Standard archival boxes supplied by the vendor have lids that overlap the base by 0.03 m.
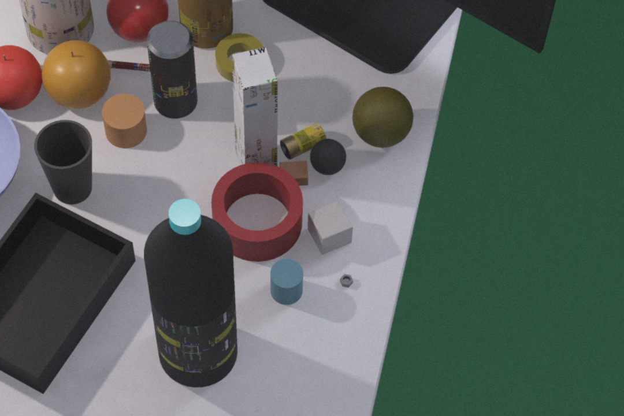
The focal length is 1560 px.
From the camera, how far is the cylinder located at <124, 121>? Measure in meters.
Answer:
Roughly 1.84 m.
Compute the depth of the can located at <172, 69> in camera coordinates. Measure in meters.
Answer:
The depth is 1.79 m.
